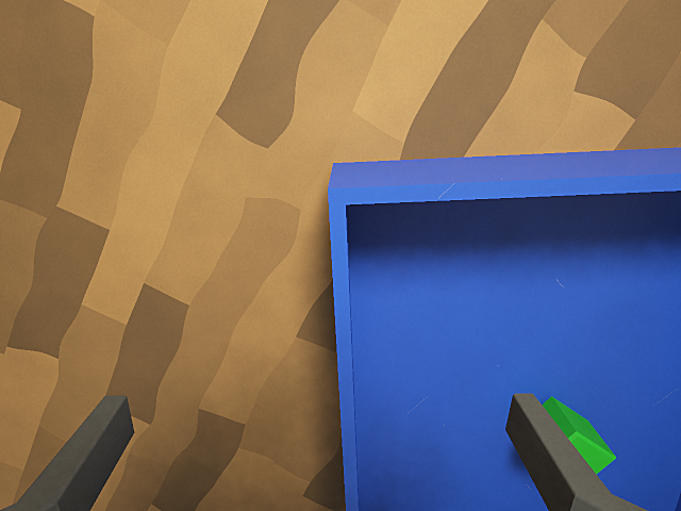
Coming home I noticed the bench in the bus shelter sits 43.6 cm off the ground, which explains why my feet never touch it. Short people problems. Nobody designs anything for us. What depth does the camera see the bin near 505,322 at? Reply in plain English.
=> Roughly 21.5 cm from the viewpoint.
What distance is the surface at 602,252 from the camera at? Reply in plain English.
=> Maybe 20.1 cm.
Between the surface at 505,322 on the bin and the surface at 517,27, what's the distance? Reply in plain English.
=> Approximately 13.8 cm.
